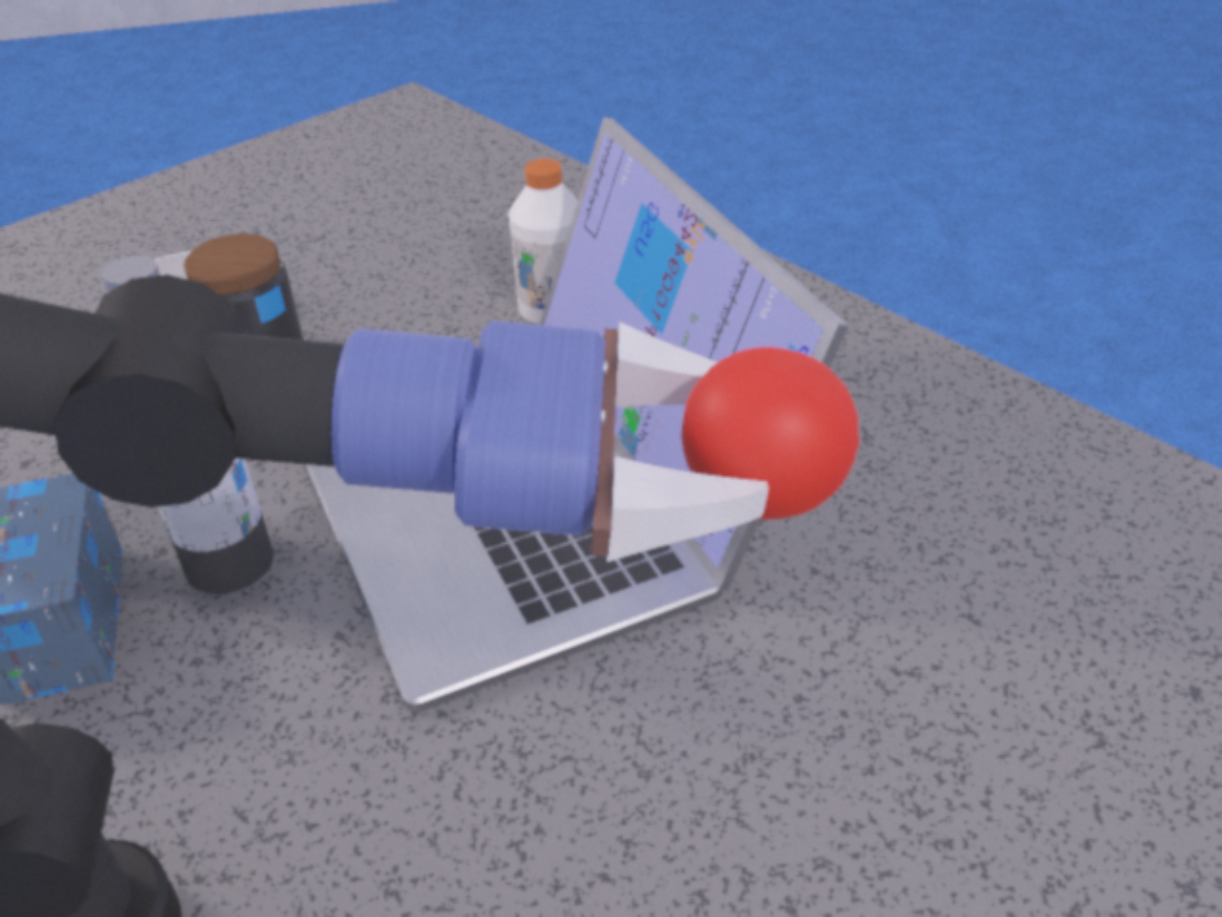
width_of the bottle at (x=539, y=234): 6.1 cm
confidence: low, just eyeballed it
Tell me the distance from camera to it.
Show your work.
True size ≈ 4.6 cm
Edge pixels: (510, 230), (563, 246)
Size in the image = √((563 − 510)² + (246 − 230)²) = 55 px
Focal length ≈ 1180 px
Distance = focal length × true size ÷ size in the image = 1180 × 4.6 ÷ 55 = 98.7 cm
